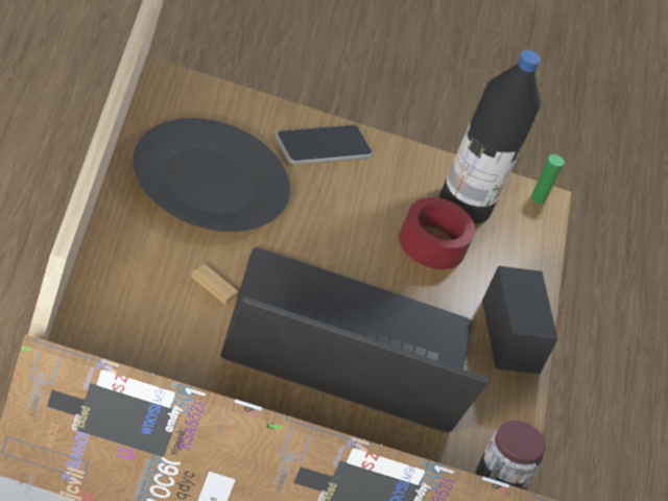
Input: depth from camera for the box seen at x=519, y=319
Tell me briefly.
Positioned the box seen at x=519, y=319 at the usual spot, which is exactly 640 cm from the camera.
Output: It's 640 cm away.
